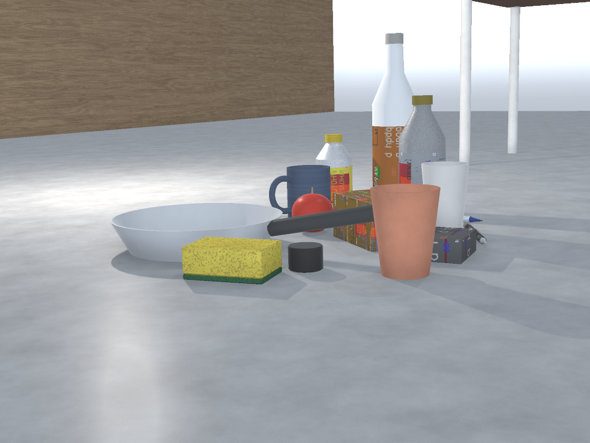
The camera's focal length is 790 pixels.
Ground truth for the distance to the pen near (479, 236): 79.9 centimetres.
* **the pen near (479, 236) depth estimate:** 79.9 centimetres
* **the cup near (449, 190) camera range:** 78 centimetres
